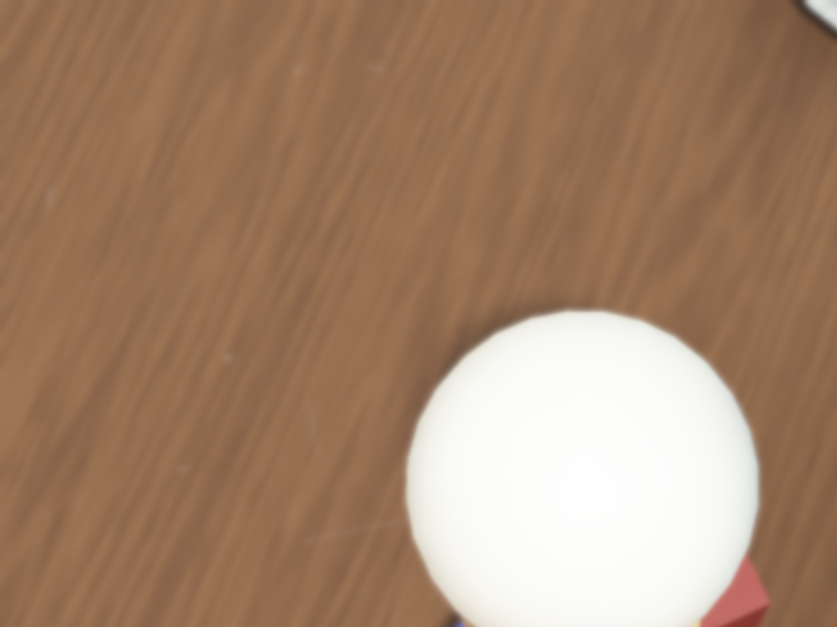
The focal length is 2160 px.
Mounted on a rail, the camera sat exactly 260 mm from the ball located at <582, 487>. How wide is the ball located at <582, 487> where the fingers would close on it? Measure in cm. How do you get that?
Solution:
Depth: about 26.0 cm (as stated)
Edge pixels: (449, 376), (717, 599)
Span in pixels = sqrt((717 - 449)^2 + (599 - 376)^2) = 349 px
True span = depth * span in pixels / focal length = 26.0 * 349 / 2160 = 4.2 cm
